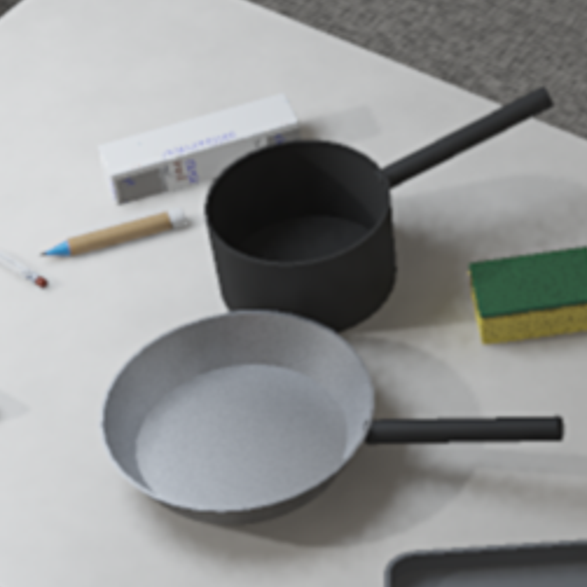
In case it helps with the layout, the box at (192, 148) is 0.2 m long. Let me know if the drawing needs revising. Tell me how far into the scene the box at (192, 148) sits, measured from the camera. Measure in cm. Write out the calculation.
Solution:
Actual size ≈ 20.0 cm (as stated)
Edge pixels: (104, 177), (297, 121)
Size in pixels = √((297 − 104)² + (177 − 121)²) = 201 px
Focal length ≈ 3020 px
Distance from the camera = focal length × actual size / size in pixels = 3020 × 20.0 / 201 = 300.5 cm
